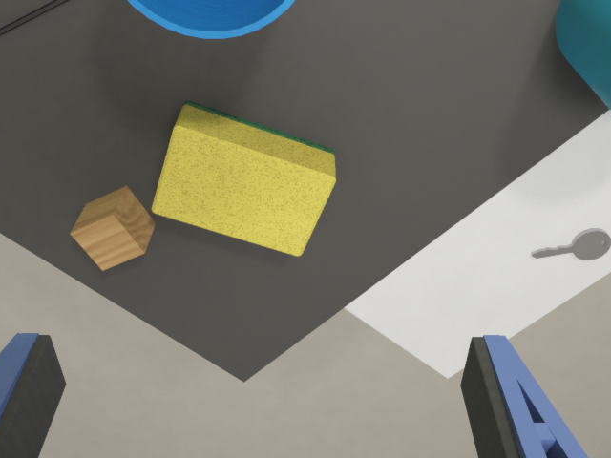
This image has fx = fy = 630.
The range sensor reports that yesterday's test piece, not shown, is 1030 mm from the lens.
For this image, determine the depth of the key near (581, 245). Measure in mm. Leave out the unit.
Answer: 459
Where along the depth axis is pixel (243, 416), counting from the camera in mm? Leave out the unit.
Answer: 1959
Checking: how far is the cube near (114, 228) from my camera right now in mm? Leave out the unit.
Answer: 416
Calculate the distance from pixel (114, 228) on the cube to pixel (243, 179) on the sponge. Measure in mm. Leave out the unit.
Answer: 97
